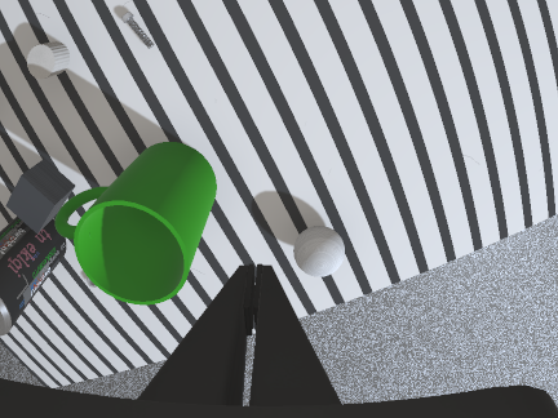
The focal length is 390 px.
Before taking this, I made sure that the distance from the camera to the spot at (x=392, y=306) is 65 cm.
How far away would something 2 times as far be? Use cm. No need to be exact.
130 cm.
